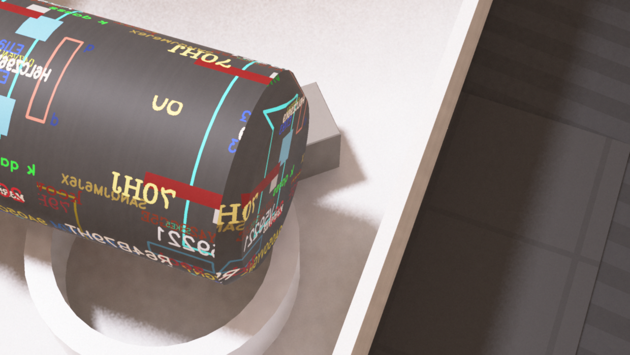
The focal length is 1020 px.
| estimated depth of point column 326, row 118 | 37 cm |
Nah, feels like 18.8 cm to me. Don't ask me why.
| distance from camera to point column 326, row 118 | 37 cm |
